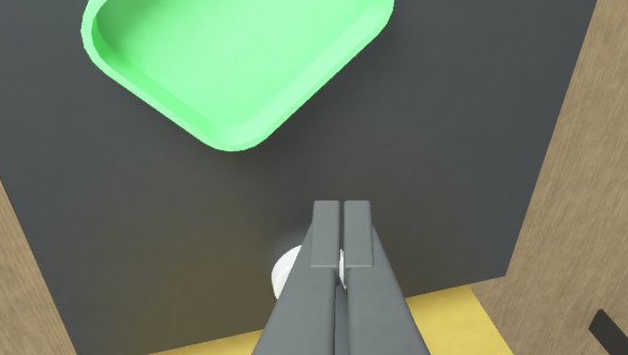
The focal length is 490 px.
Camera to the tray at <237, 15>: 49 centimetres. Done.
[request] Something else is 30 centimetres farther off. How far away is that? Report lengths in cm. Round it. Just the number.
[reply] 79
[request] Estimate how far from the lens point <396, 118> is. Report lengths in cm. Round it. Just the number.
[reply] 61
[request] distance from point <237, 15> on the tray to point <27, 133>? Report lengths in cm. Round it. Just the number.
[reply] 24
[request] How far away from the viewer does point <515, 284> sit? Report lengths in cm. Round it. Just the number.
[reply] 306
